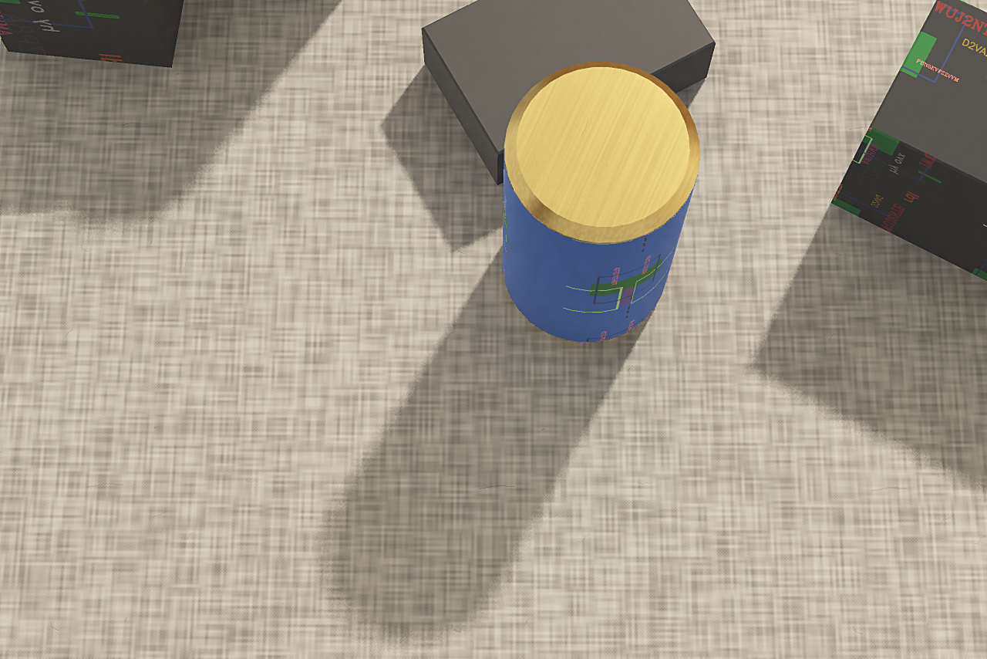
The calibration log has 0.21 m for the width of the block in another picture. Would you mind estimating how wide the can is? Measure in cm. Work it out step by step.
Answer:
Distance from the camera ~ 58.7 cm
Edges: (504, 200), (689, 203)
Apparent size = sqrt((689 - 504)**2 + (203 - 200)**2) = 185 px
Focal length ~ 1730 px
True size = distance from the camera * apparent size / focal length = 58.7 * 185 / 1730 = 6.3 cm
